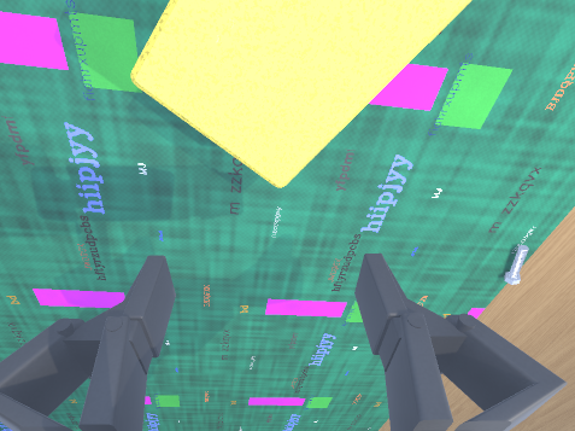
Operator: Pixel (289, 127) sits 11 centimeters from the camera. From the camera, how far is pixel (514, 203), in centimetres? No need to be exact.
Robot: 19
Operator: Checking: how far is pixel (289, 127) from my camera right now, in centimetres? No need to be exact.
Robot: 11
